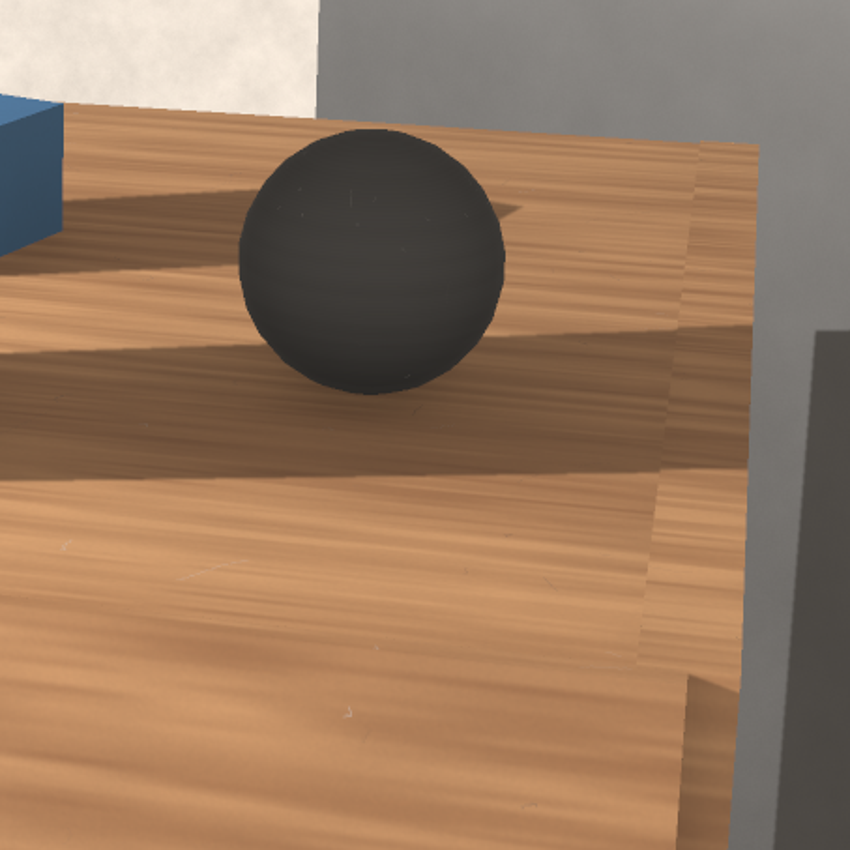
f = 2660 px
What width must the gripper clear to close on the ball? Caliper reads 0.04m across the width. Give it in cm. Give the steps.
True size ≈ 4.0 cm, as given
There's nothing to calculate: the width is 4.0 cm.
